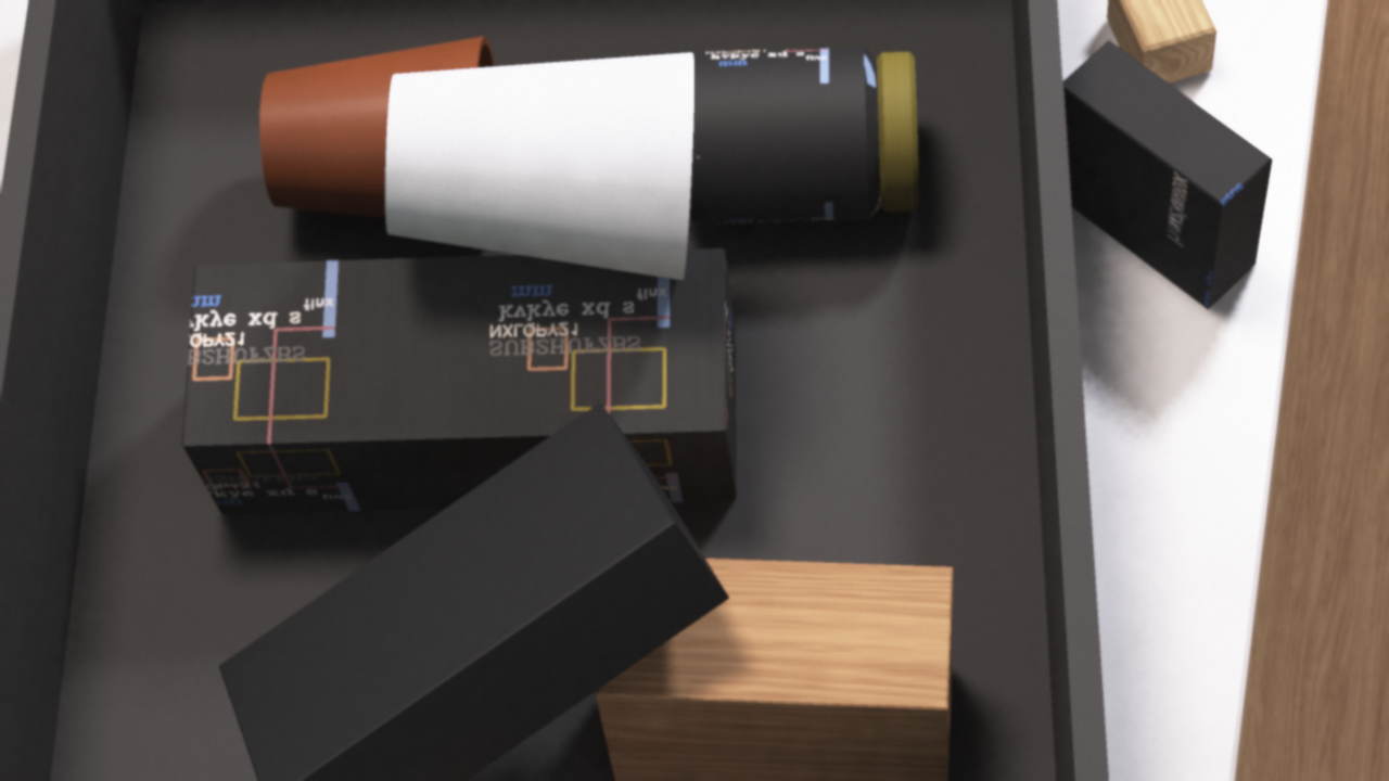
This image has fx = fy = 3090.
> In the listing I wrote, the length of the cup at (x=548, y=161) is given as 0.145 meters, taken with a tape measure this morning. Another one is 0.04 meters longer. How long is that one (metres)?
0.185 meters
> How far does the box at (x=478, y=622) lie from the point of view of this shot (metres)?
1.37 meters
